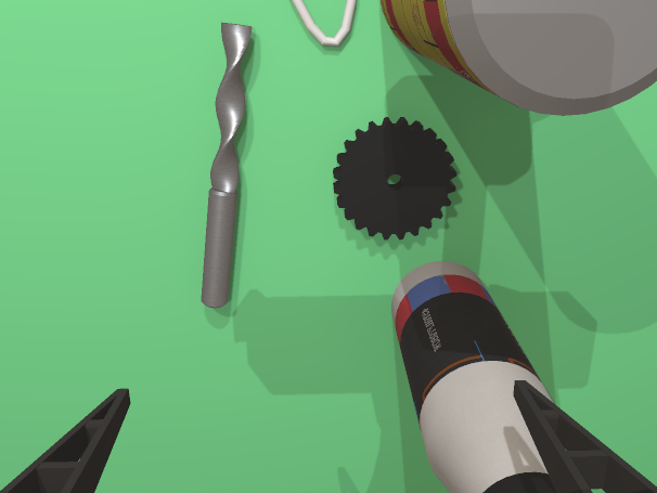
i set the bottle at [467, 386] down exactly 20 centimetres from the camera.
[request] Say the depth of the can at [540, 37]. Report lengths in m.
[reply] Around 0.122 m.
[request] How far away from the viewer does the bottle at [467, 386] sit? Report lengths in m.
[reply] 0.2 m.
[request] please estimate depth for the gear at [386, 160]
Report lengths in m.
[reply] Around 0.261 m.
